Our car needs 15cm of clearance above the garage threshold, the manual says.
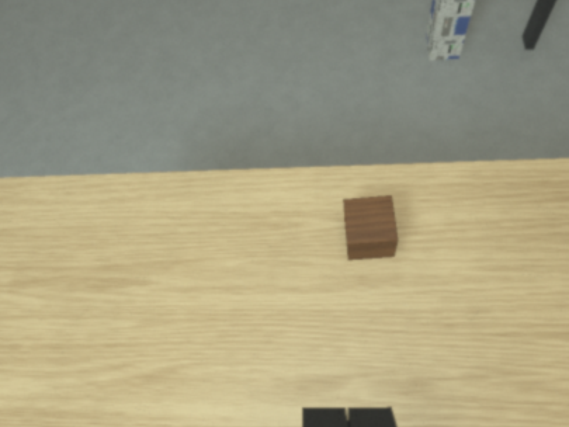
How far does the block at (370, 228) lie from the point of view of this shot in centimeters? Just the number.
40.7
